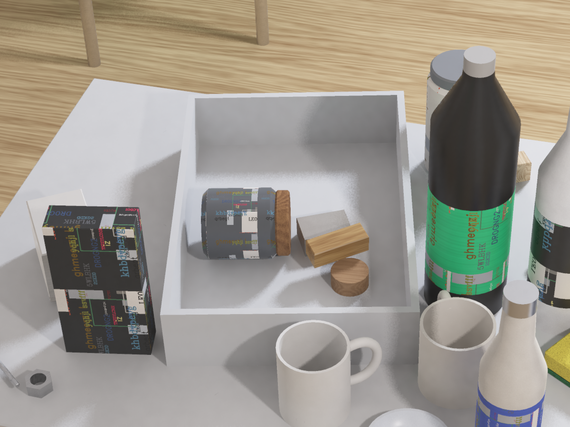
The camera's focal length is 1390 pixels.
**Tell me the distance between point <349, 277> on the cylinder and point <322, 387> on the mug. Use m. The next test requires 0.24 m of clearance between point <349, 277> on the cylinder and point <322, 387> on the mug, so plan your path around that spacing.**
0.2 m

